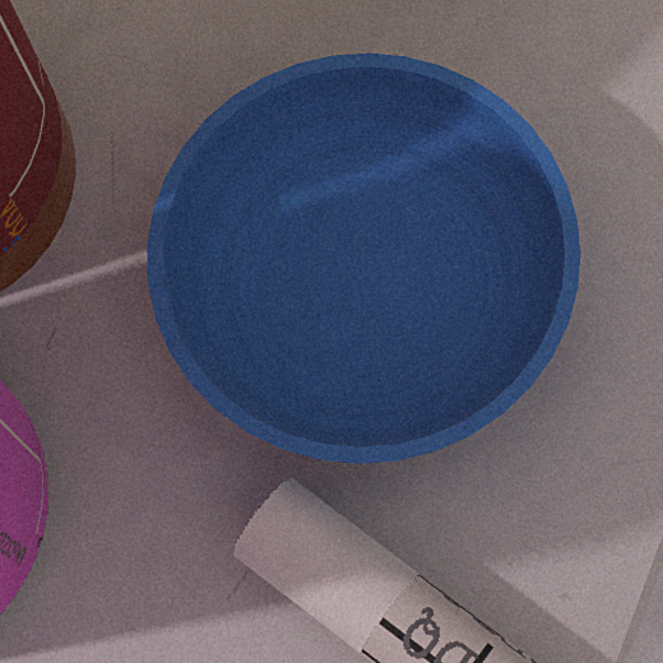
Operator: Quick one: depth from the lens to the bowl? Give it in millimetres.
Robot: 349mm
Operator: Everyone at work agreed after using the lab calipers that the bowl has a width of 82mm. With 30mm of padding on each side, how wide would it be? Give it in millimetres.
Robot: 142mm
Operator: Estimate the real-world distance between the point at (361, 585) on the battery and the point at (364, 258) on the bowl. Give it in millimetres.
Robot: 69mm
